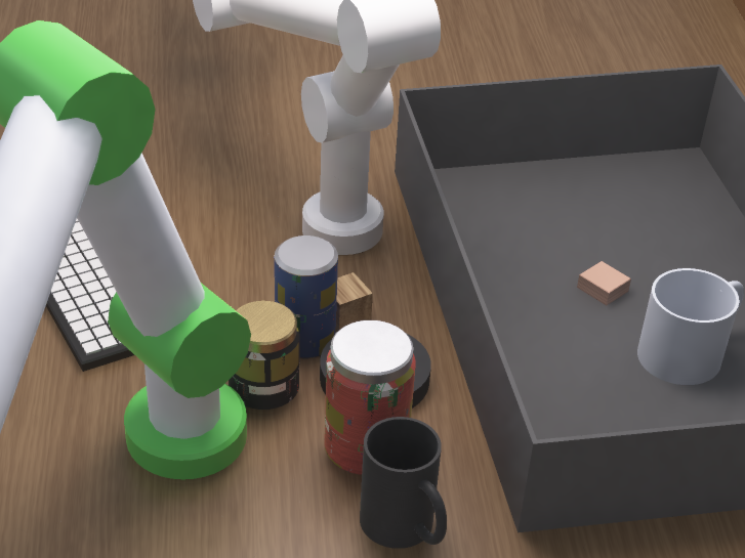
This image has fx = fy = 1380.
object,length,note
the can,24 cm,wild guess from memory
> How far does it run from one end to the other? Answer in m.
0.13
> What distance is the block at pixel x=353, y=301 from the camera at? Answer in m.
1.49
